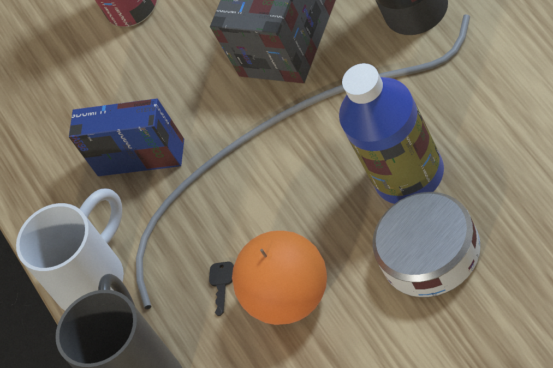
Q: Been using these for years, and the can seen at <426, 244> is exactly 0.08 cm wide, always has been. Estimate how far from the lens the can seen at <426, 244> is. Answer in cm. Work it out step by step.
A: 0.08 cm can't be right, so I'll go by the picture.
Actual size ≈ 8.4 cm
Edge pixels: (380, 267), (472, 221)
Size in the image = √((472 - 380)² + (267 - 221)²) = 103 px
Focal length ≈ 2090 px
Depth = focal length × actual size / size in the image = 2090 × 8.4 / 103 = 170.4 cm
